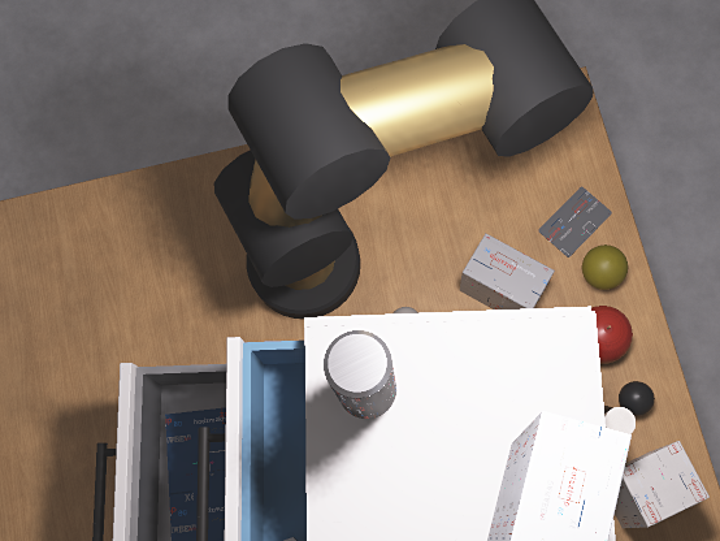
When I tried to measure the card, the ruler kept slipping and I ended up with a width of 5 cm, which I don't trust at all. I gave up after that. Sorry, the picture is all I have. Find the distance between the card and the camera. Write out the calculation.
Actual size ≈ 5.3 cm
Opposite edges: (560, 207), (589, 235)
Size in the image = √((589 - 560)² + (235 - 207)²) = 40 px
Focal length ≈ 910 px
Distance from the camera = focal length · actual size / size in the image = 910 · 5.3 / 40 = 120.6 cm
